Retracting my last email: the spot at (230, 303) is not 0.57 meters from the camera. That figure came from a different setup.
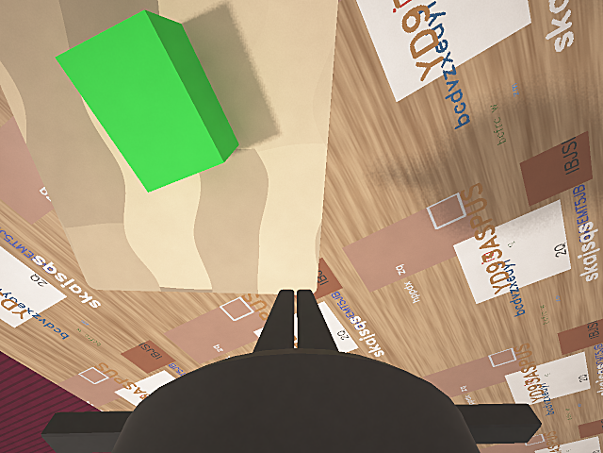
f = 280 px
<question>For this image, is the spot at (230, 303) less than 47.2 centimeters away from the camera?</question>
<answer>yep</answer>
